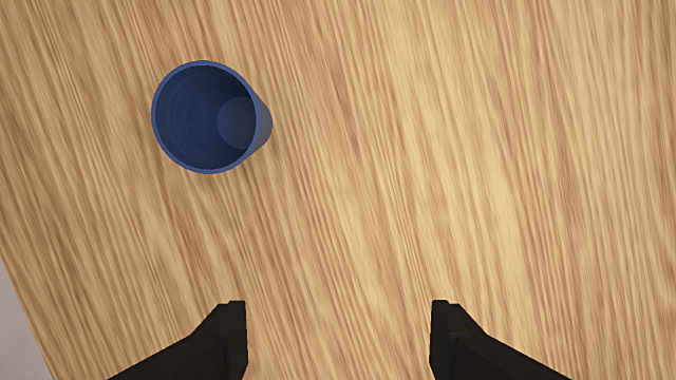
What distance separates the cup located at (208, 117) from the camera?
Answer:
Approximately 28.9 centimetres.
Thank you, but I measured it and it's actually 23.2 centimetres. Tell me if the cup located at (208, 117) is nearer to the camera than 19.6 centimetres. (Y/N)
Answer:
N.
